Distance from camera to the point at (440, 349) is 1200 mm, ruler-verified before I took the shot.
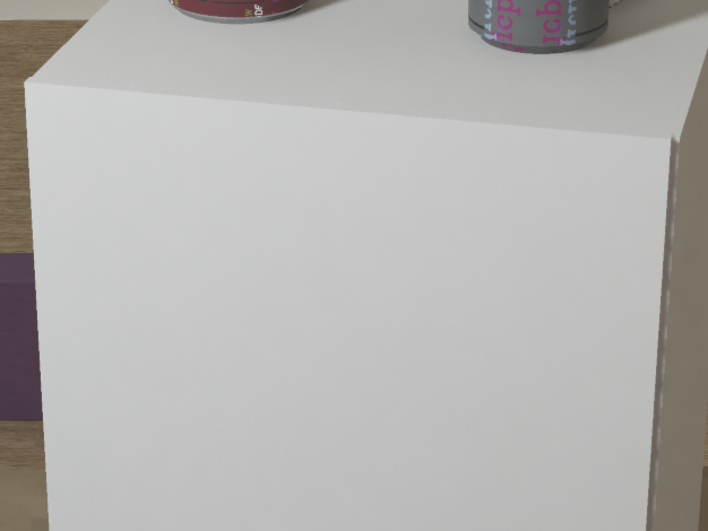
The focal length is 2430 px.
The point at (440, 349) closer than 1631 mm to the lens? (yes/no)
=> yes
